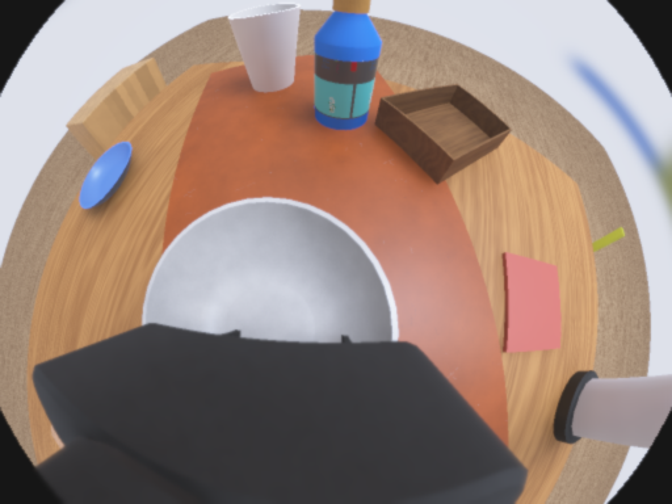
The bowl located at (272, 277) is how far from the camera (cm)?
The bowl located at (272, 277) sits about 15.5cm away.
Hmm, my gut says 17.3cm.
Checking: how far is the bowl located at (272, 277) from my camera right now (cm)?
15.5cm or so.
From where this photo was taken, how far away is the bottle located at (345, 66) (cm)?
Close to 14.4cm.
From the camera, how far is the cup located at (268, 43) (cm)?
Approximately 16.9cm.
